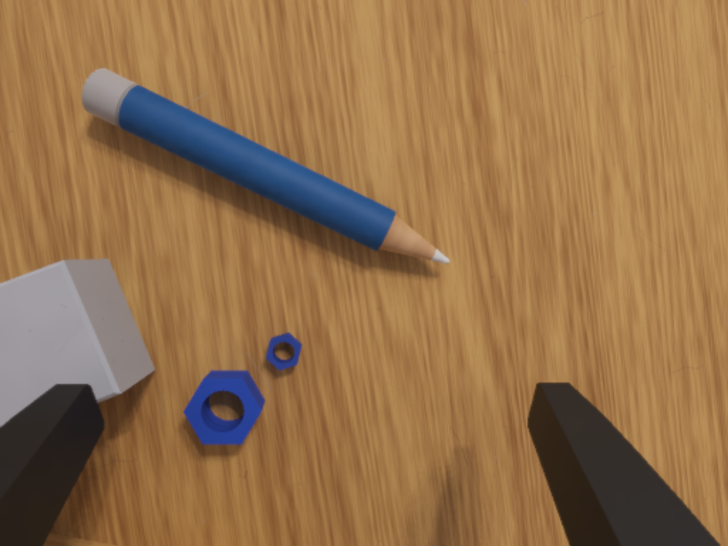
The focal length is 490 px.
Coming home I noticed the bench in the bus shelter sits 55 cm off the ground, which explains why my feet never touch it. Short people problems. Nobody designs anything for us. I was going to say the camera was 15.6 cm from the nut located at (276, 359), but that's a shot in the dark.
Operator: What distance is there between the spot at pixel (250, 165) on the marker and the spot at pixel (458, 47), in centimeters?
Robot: around 7.6 cm
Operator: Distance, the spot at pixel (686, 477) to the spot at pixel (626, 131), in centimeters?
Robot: around 11.8 cm
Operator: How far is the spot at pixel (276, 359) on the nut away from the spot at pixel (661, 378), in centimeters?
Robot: around 12.8 cm
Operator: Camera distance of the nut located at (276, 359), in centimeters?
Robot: around 14.8 cm
